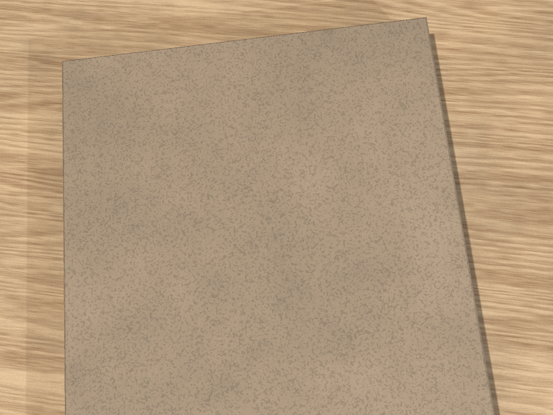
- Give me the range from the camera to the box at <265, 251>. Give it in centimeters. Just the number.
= 37.8
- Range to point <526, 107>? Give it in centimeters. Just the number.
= 42.6
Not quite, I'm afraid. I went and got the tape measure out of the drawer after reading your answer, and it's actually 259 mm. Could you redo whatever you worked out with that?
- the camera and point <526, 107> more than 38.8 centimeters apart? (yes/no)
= No.
